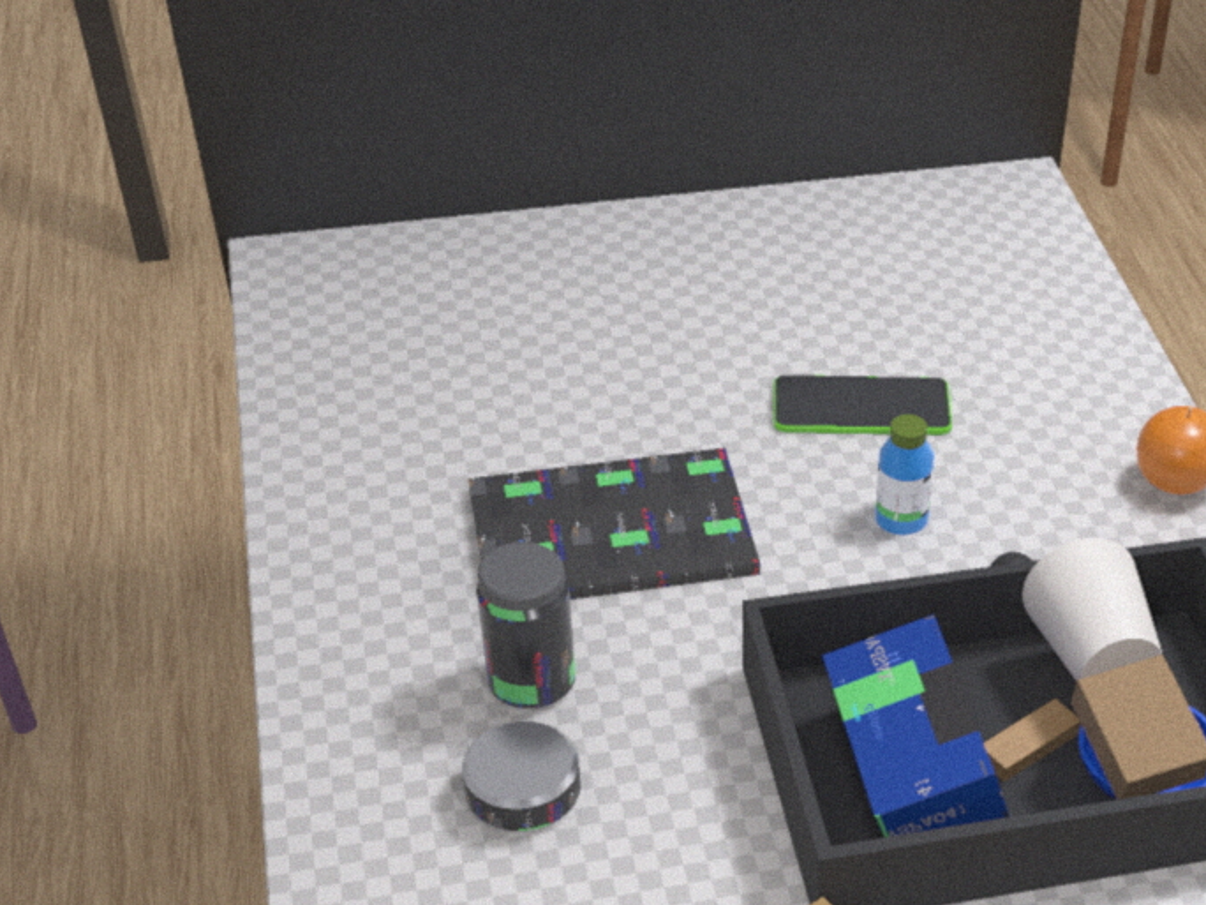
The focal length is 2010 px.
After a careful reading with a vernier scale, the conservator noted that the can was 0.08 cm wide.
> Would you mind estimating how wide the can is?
I think there's been a mix-up: it looks like 0.08 metres, not 0.08 cm.
